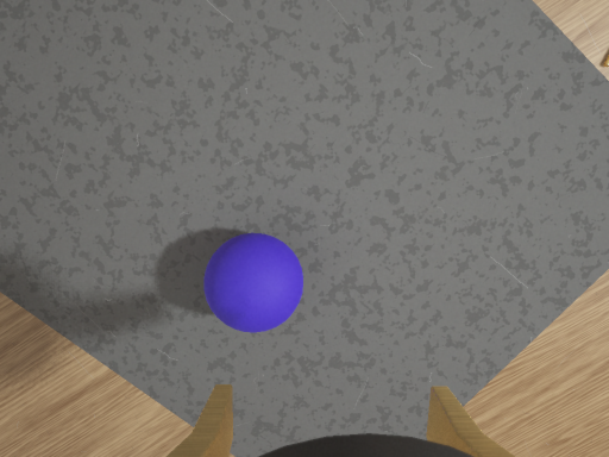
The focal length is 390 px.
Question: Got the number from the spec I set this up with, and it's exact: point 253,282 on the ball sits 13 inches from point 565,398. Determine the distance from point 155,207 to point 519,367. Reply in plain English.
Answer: 14.3 inches

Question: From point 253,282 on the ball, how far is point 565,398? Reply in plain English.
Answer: That's given as 13 inches.

